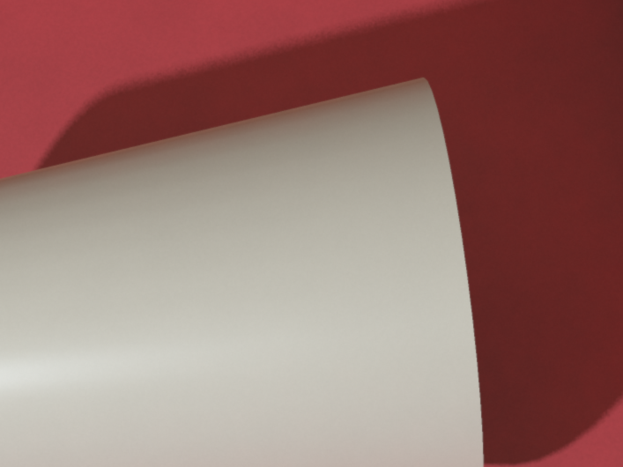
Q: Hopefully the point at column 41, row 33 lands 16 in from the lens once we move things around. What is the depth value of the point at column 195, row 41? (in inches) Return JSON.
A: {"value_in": 20.2}
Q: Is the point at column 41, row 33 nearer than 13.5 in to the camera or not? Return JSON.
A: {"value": false}
